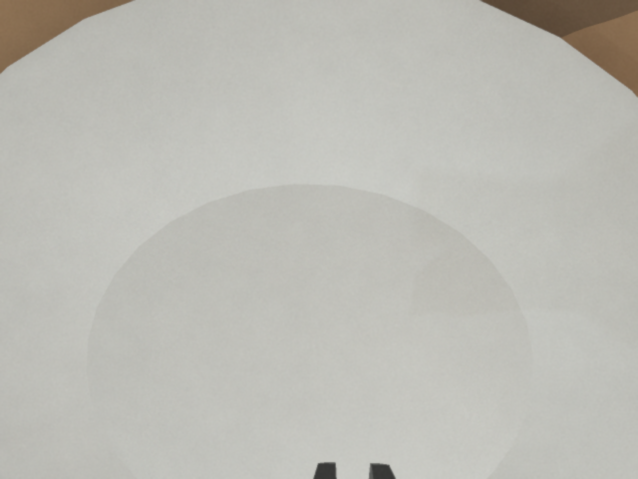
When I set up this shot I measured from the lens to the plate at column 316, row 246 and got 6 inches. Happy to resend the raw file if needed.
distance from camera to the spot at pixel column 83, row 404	7 inches
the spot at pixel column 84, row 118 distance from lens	5 inches
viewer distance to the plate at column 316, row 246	6 inches
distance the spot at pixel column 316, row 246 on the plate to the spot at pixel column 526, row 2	3 inches
